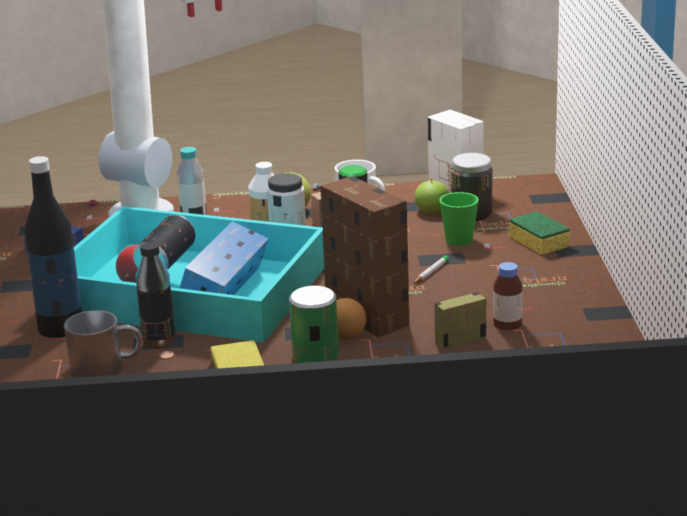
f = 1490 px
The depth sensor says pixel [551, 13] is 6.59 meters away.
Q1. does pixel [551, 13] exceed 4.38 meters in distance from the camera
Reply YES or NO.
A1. YES

